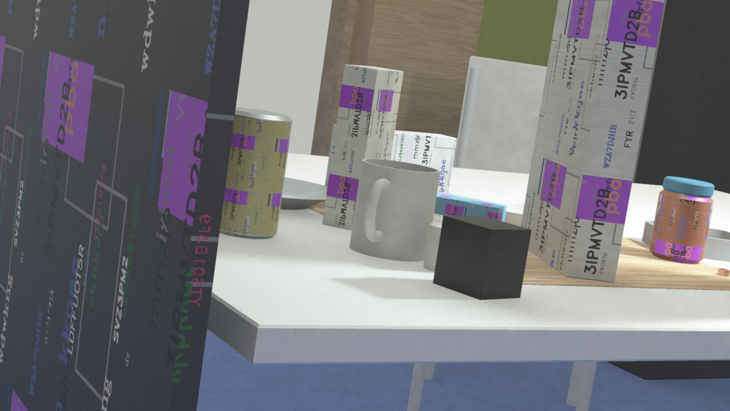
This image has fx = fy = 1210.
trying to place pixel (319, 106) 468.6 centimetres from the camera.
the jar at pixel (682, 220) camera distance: 141.7 centimetres.
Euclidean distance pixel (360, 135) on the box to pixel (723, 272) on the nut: 44.7 centimetres.
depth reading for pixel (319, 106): 364.4 centimetres.
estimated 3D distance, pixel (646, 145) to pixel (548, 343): 266.5 centimetres.
